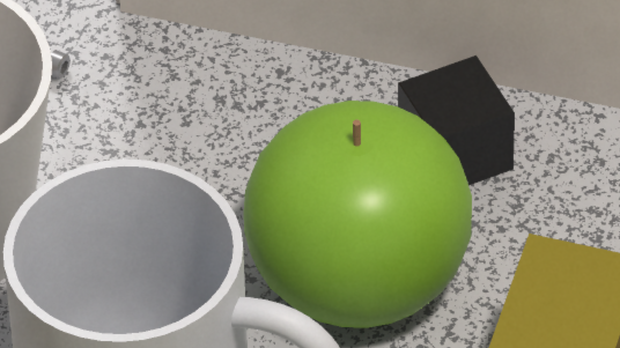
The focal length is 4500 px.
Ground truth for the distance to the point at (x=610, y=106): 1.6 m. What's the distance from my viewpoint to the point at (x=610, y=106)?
1.6 m.
